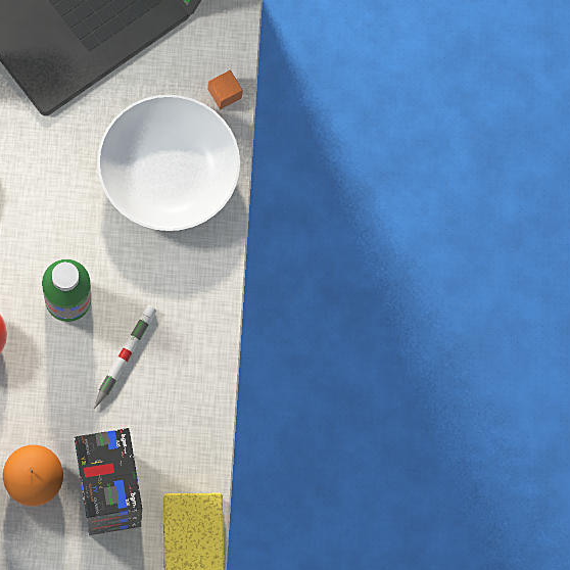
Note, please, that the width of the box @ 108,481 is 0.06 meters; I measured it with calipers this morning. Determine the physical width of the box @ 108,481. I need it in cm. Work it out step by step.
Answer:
True span ≈ 6.0 cm (given)
There's nothing to calculate: the width is 6.0 cm.
